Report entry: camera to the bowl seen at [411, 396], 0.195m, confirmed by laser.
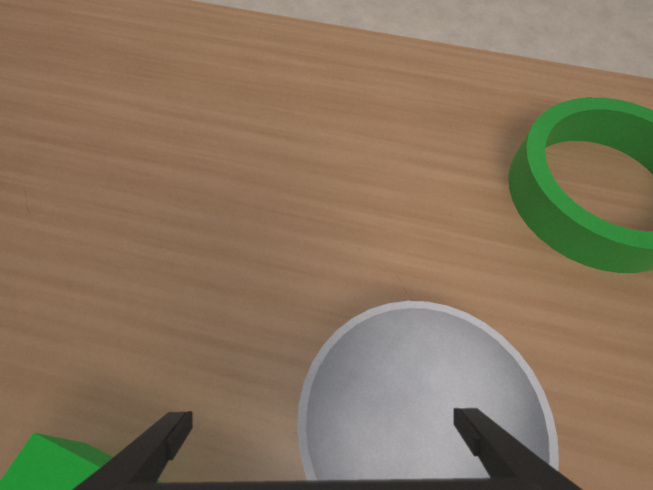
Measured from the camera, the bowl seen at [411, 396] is 0.195m away.
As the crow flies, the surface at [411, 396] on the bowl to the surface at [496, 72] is 0.236m.
